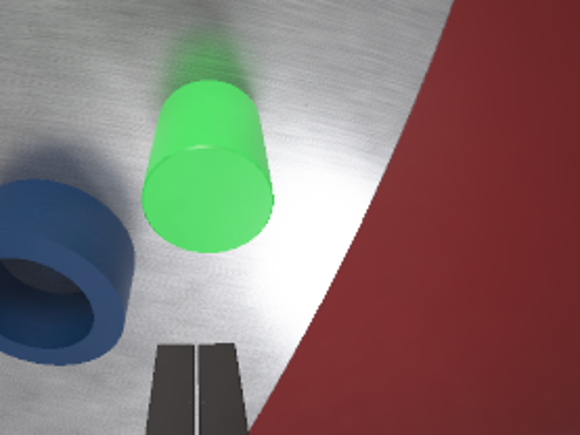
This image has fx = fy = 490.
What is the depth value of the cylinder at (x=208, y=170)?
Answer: 181 mm
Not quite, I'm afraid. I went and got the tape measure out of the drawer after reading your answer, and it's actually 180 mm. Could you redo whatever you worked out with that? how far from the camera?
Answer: 180 mm
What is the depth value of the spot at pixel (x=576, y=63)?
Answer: 1263 mm
